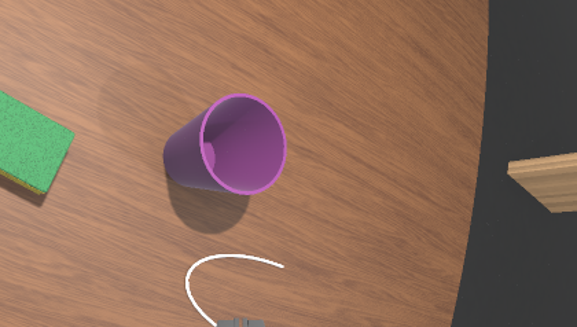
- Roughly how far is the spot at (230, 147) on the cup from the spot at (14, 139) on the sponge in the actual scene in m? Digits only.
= 0.213
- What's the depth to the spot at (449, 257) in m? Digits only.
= 0.754
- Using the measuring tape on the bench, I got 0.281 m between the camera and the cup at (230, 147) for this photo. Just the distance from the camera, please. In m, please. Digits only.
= 0.281
